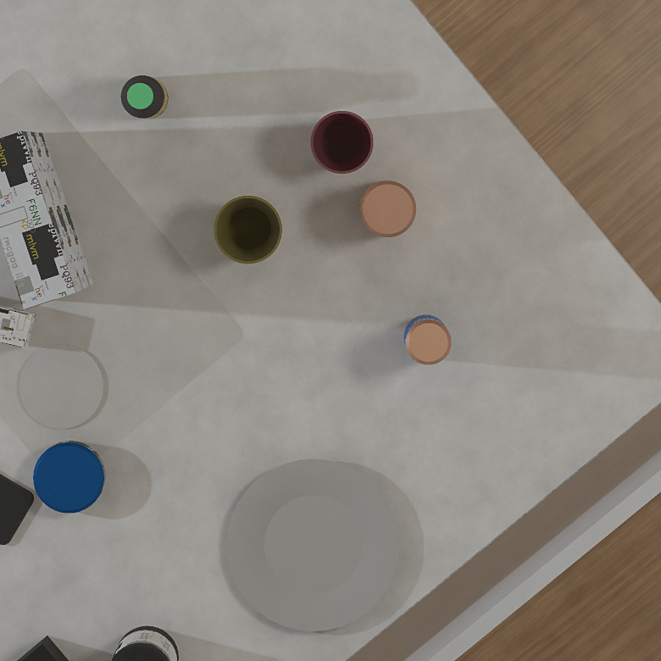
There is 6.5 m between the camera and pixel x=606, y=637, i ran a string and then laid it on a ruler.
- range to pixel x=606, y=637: 6.5 m
